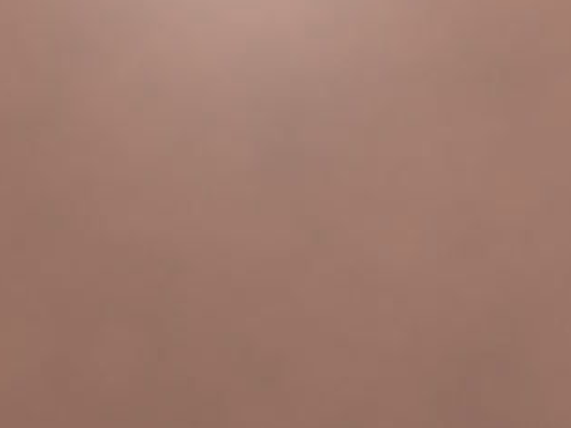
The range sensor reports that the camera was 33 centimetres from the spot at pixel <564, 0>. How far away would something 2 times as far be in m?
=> 0.66 metres
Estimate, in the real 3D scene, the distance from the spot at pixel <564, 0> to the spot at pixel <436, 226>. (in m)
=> 0.093 metres
